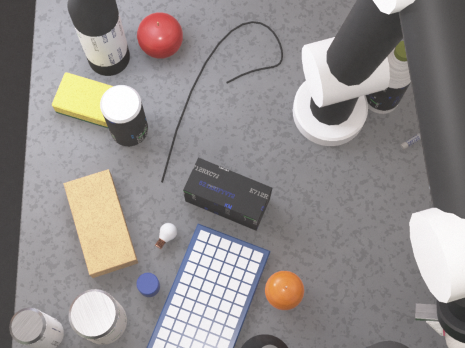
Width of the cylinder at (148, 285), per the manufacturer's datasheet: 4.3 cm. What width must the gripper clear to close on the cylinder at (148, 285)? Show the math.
True size = 4.3 cm (from the question)
So the width is 4.3 cm.
